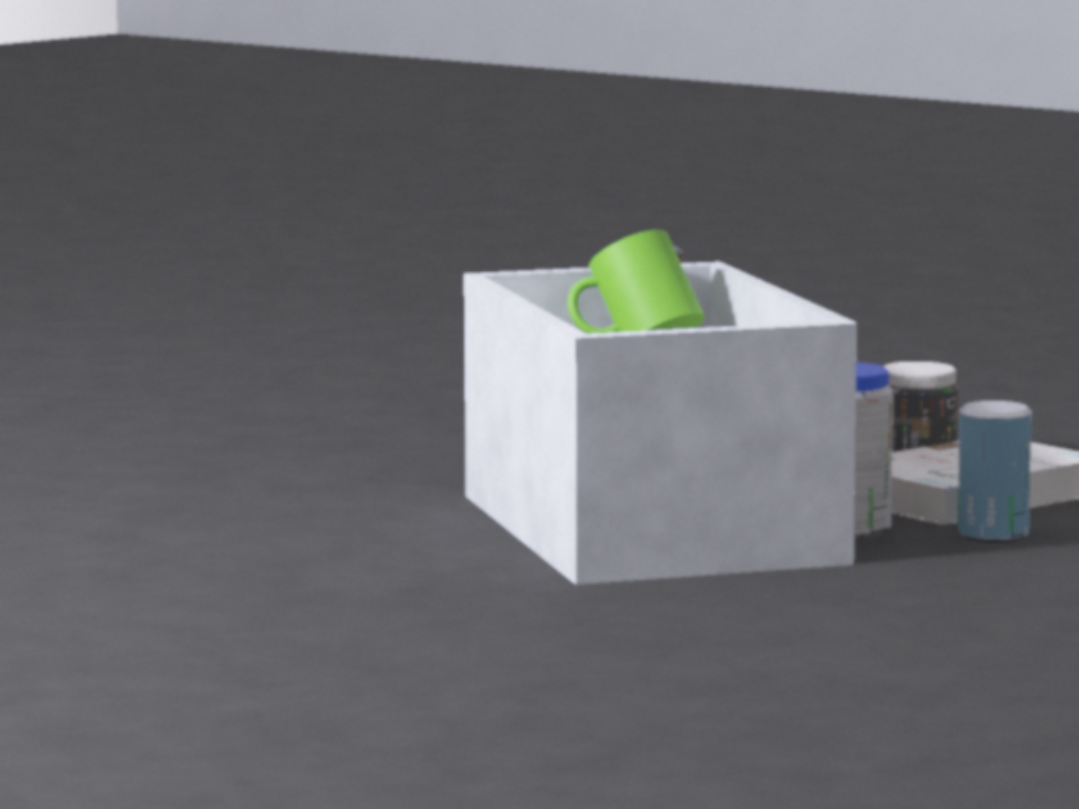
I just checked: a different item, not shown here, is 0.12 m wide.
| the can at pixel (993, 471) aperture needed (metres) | 0.06 |
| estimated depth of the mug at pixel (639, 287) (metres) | 3.42 |
